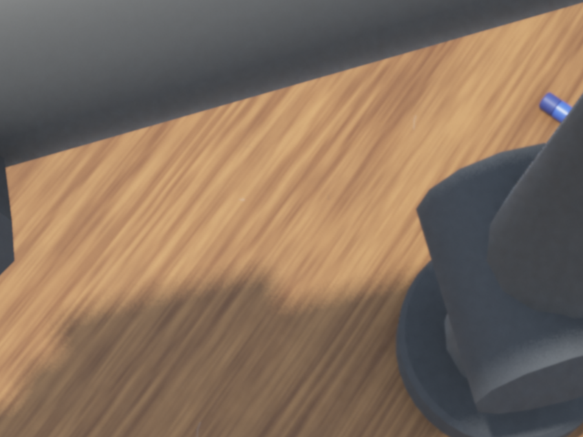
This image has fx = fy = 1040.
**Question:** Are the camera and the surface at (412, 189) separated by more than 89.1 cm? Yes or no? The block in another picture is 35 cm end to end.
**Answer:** no

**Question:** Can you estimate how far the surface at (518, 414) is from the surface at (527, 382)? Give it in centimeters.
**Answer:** 12.2 cm

